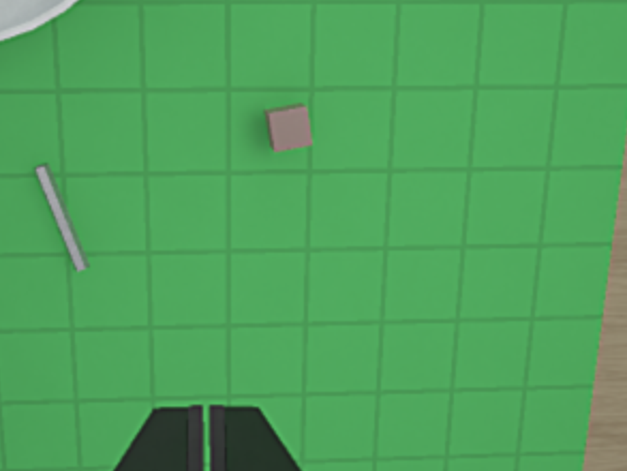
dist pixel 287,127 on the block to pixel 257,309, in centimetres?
9.6

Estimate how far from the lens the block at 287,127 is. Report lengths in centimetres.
36.3

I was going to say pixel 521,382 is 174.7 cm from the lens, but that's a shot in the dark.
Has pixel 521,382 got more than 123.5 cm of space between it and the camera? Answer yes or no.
no

